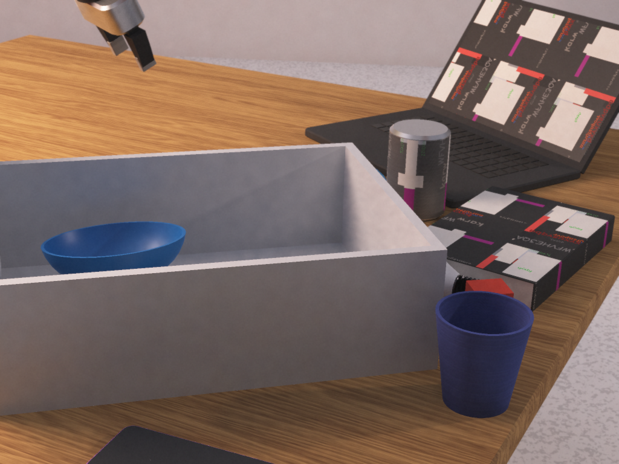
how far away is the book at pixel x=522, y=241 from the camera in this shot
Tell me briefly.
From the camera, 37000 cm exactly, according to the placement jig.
That 37000 cm doesn't fit this picture. I'd estimate 118.7 cm.
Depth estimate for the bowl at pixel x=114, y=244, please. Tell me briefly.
Maybe 111.4 cm.
